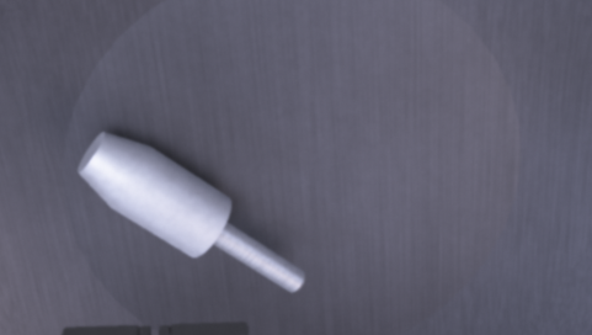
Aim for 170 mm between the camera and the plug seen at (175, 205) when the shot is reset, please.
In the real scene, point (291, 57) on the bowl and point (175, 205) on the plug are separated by 28 mm, point to point.
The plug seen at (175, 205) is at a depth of 129 mm.
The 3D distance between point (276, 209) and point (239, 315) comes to 22 mm.
